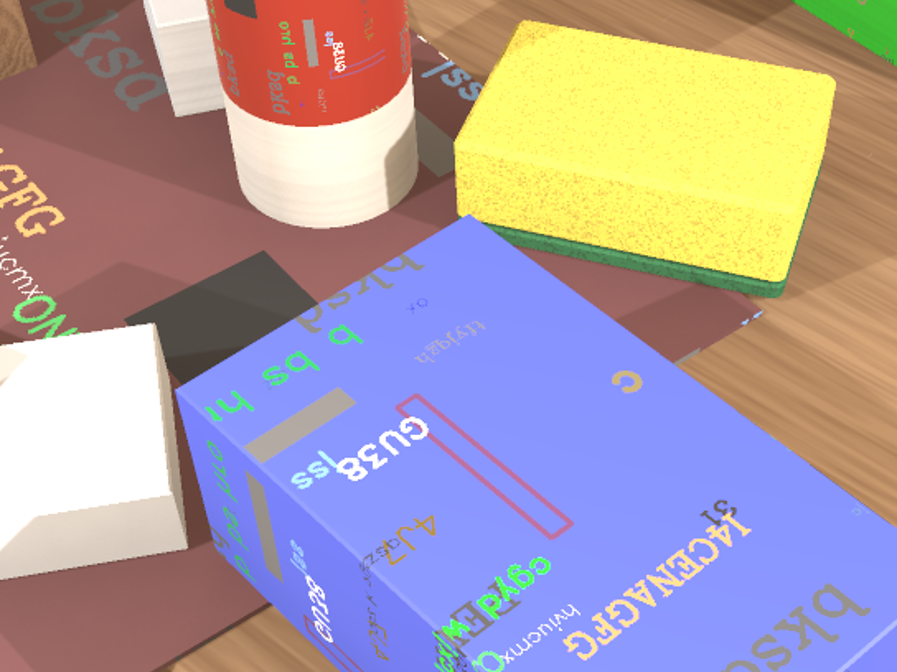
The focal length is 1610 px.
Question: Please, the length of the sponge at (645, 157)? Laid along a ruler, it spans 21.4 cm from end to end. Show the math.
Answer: Physical span: about 21.4 cm (your figure)
There's nothing to calculate: the length is 21.4 cm.
